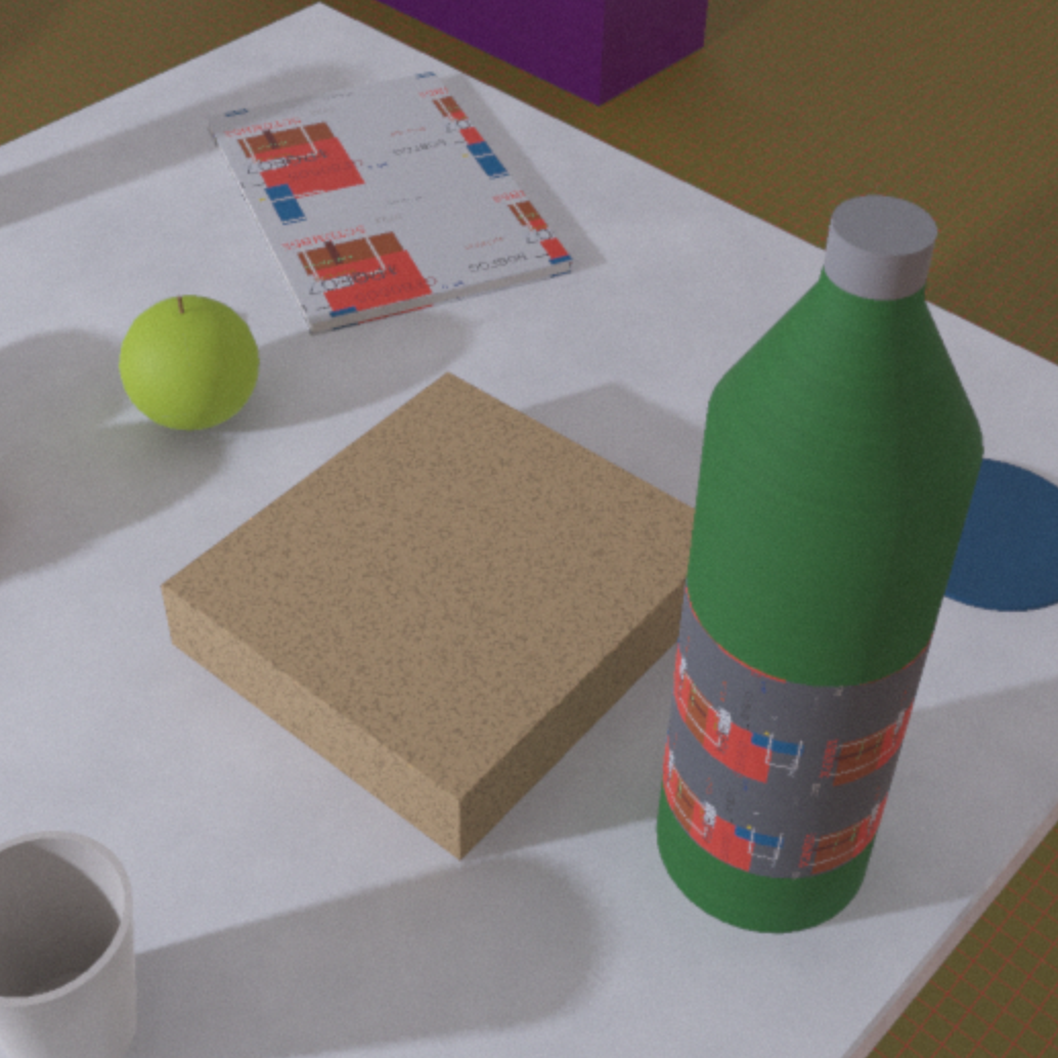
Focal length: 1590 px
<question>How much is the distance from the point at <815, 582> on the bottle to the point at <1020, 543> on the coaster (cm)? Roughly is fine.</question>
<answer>33 cm</answer>
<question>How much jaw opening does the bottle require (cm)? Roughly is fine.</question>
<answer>8 cm</answer>
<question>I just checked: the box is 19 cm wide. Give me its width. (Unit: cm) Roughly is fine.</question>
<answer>19 cm</answer>
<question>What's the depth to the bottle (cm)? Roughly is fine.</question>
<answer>47 cm</answer>
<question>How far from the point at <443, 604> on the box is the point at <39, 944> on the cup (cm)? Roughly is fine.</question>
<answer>21 cm</answer>
